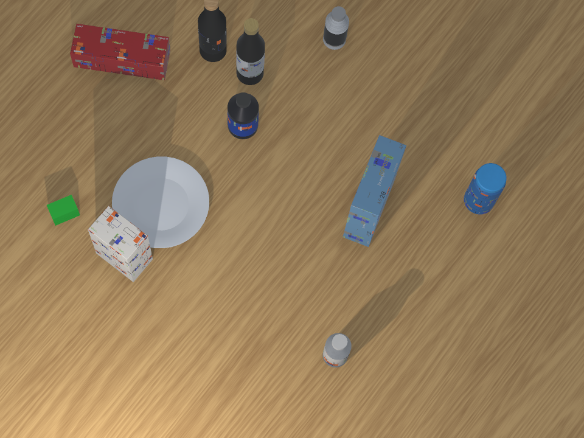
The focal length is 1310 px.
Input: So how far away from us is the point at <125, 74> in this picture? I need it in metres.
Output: 2.85 meters, roughly.
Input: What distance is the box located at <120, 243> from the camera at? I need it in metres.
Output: Around 2.56 meters.
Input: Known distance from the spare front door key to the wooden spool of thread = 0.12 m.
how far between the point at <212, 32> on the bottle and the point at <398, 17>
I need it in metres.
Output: Approximately 0.45 meters.
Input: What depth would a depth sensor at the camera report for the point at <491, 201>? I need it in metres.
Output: Roughly 2.7 meters from the viewpoint.
